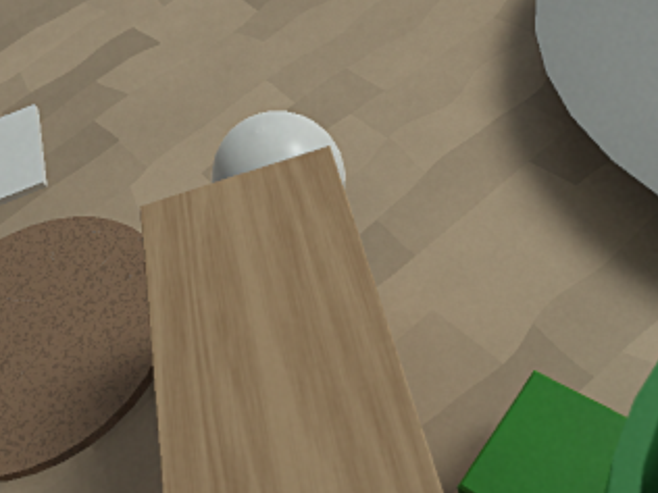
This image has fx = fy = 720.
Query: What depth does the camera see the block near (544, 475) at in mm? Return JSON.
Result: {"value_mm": 145}
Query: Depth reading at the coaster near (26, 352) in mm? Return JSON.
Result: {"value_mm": 221}
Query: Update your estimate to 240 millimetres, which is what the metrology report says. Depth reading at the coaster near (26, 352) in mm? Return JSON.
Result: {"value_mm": 240}
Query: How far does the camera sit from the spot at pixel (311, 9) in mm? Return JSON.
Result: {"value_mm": 331}
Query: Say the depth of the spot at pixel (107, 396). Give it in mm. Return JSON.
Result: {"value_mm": 222}
